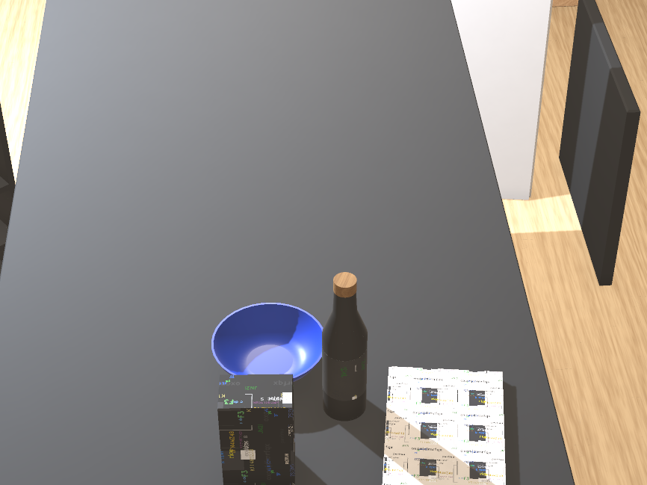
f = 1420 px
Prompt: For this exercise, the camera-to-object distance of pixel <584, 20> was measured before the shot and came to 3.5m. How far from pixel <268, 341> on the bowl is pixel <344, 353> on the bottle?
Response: ~0.22m

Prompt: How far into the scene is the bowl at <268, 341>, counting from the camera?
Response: ~2.05m

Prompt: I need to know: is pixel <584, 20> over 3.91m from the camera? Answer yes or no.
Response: no

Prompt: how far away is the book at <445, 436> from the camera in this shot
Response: ~1.89m

